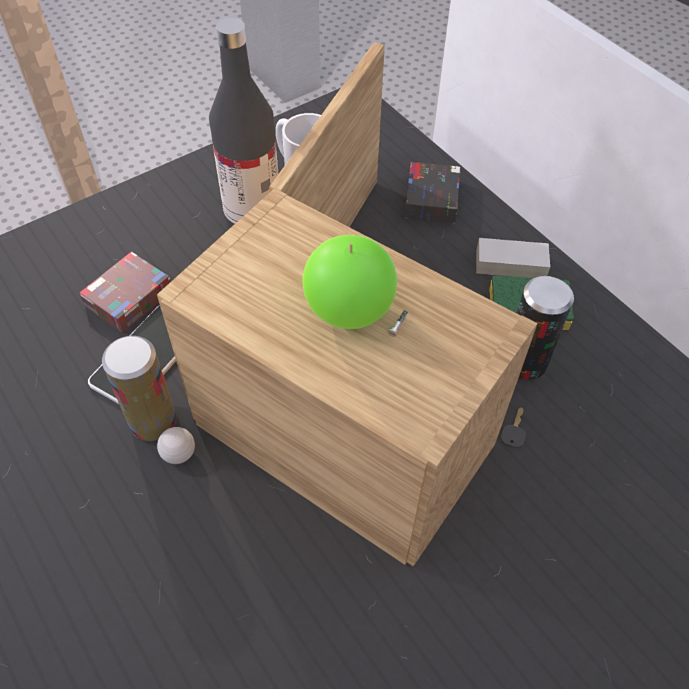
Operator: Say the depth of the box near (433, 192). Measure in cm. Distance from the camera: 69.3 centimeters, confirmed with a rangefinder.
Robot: 69.3
